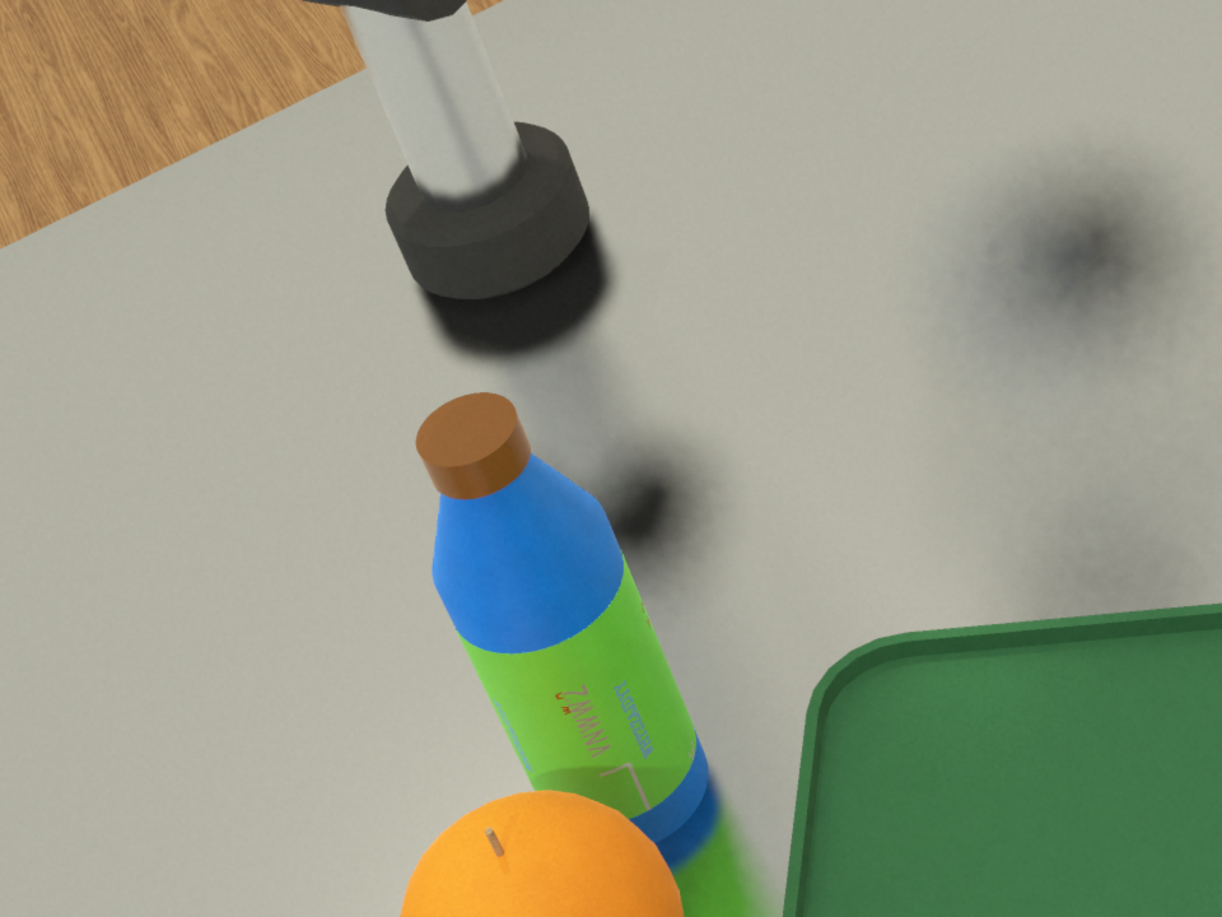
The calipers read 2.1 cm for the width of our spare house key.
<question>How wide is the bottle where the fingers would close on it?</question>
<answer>approximately 5.3 cm</answer>
